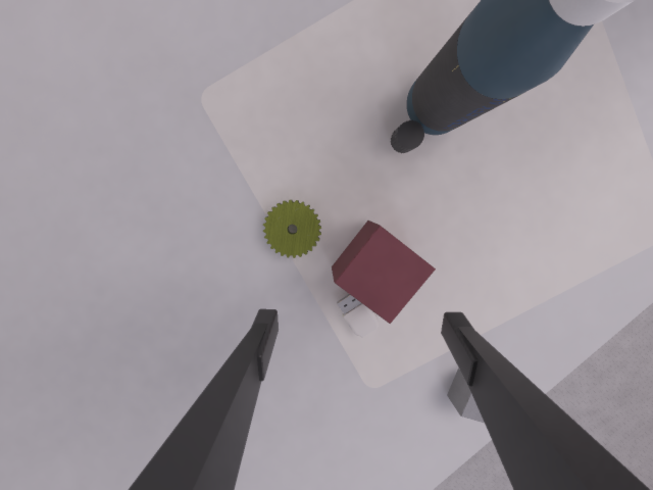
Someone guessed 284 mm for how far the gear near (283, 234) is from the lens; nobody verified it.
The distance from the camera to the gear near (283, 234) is 248 mm.
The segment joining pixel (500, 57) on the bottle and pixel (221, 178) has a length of 204 mm.
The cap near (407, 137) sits 229 mm from the camera.
